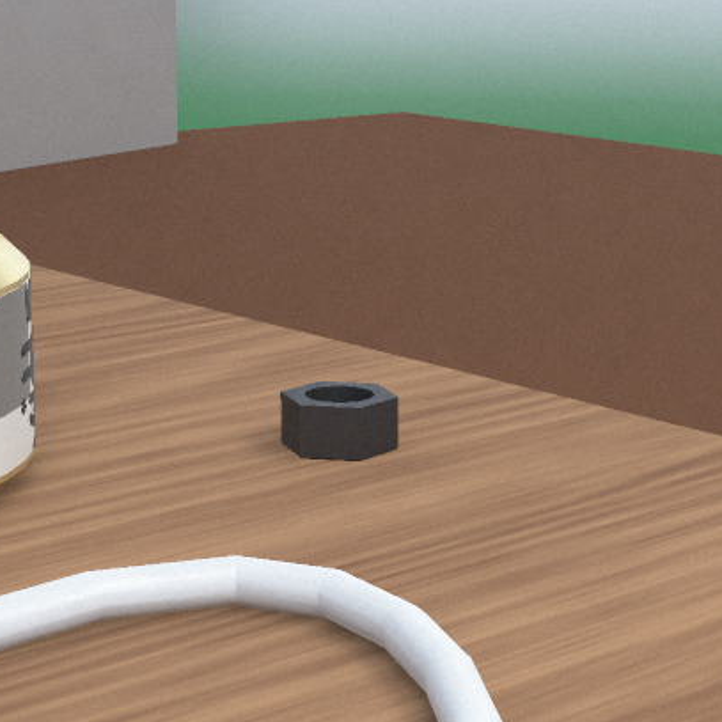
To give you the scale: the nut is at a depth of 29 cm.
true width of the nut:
1.6 cm
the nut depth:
29 cm
